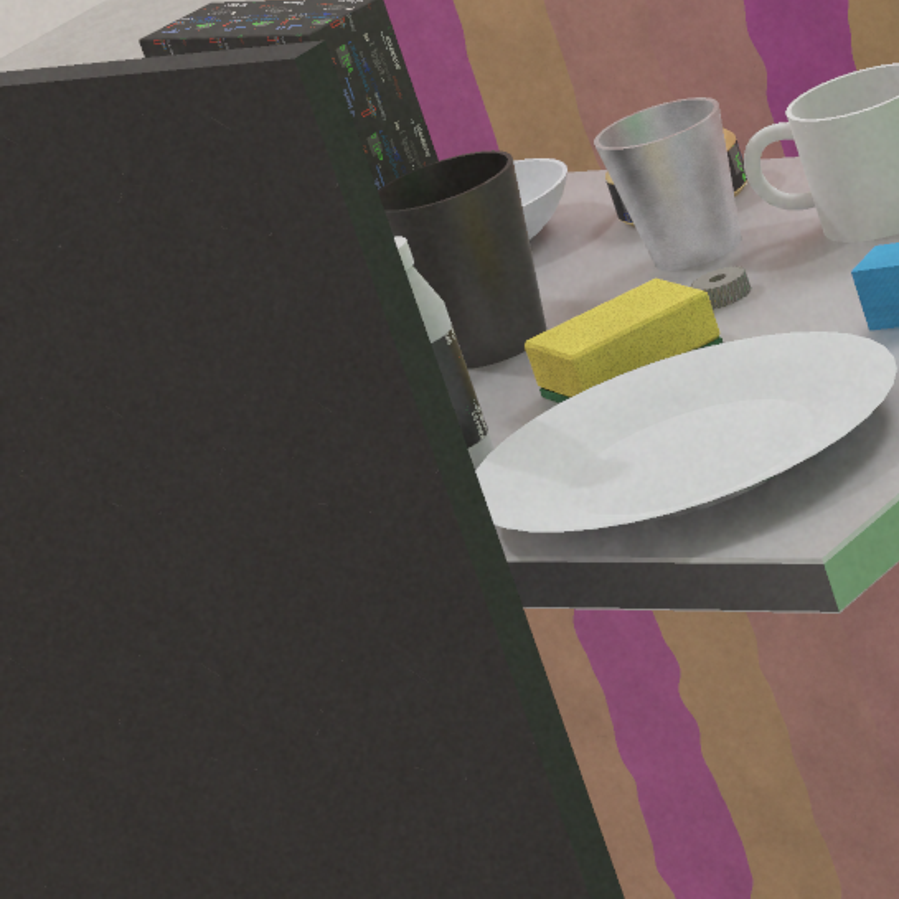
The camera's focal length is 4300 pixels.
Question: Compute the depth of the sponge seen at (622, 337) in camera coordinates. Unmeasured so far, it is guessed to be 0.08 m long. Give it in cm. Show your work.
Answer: True size ≈ 10.4 cm
Edges: (533, 368), (709, 303)
Apparent size = √((709 - 533)² + (368 - 303)²) = 188 px
Depth = focal length × true size / apparent size = 4300 × 10.4 / 188 = 237.9 cm
